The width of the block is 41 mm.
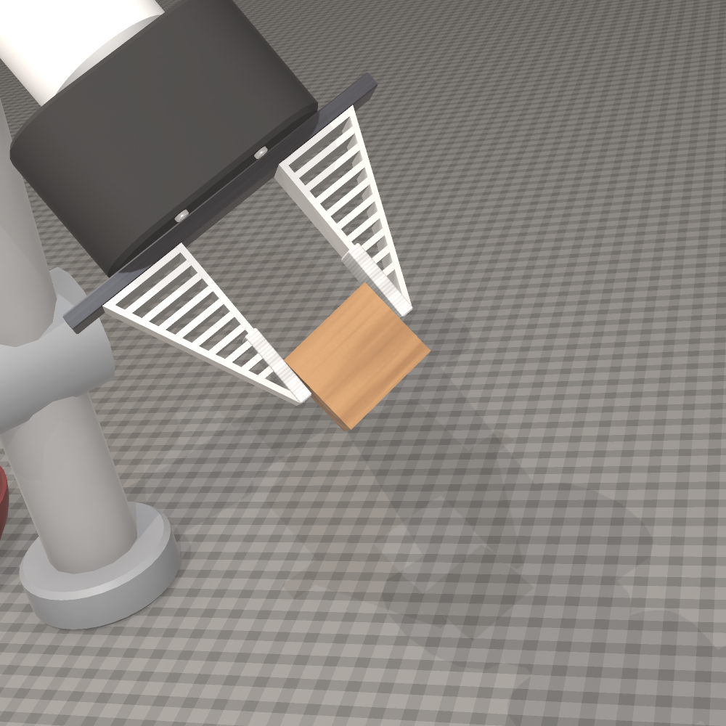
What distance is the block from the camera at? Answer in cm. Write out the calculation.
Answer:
Actual size ~ 4.1 cm (given)
Edges: (313, 398), (398, 316)
Apparent size = sqrt((398 - 313)**2 + (398 - 316)**2) = 118 px
Focal length ~ 1220 px
Distance from the camera = focal length * actual size / apparent size = 1220 * 4.1 / 118 = 42.4 cm
